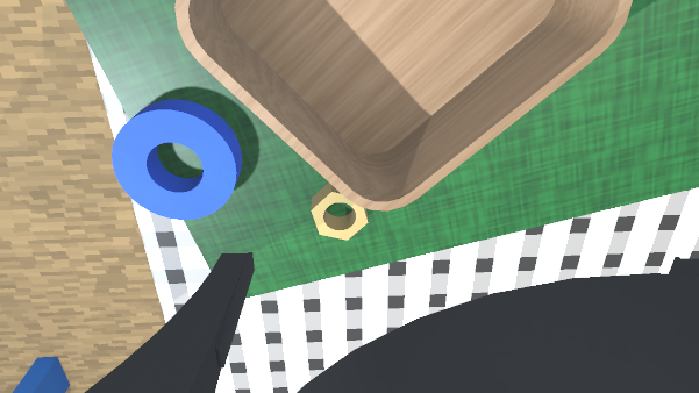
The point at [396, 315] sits 0.356 m from the camera.
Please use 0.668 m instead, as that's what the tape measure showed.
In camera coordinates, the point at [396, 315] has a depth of 0.668 m.
